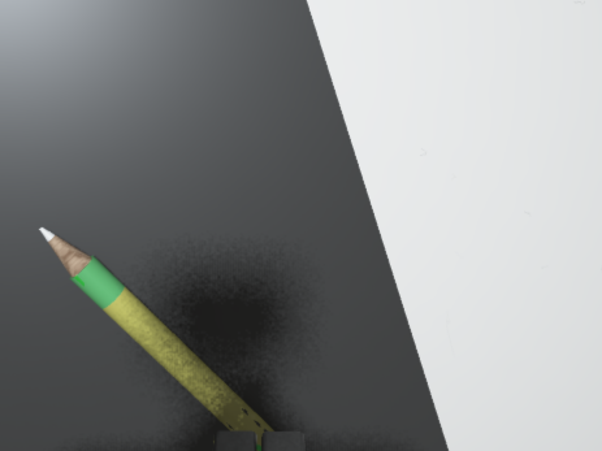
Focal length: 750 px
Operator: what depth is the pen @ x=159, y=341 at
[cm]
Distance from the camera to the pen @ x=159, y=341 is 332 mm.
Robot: 33.2 cm
